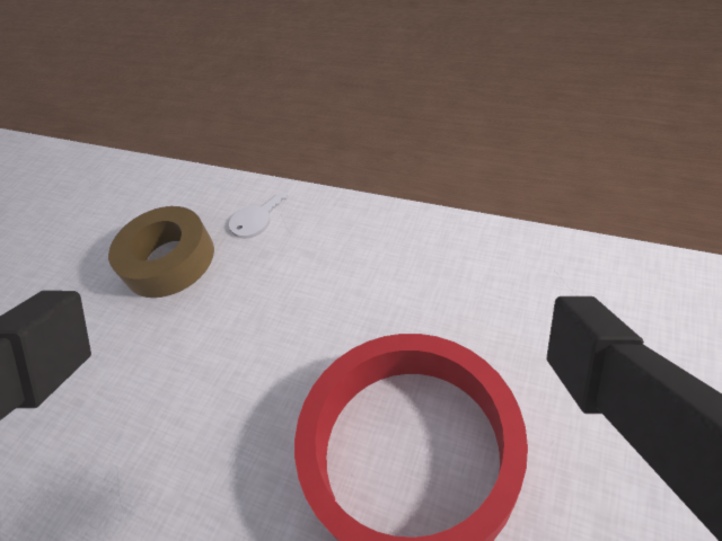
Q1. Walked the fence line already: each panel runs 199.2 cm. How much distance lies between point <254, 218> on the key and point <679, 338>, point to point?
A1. 24.5 cm

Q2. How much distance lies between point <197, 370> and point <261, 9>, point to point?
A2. 218.3 cm

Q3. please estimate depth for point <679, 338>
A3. 23.8 cm

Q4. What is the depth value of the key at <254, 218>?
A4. 32.6 cm

